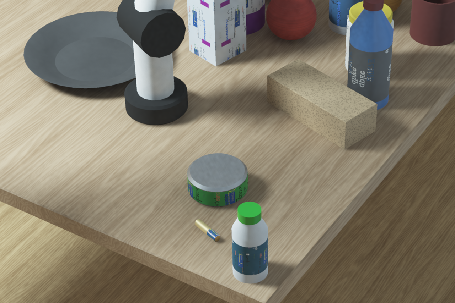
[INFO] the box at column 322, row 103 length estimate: 18 cm
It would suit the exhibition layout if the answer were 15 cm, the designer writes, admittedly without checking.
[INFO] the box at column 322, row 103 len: 18 cm
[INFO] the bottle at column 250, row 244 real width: 5 cm
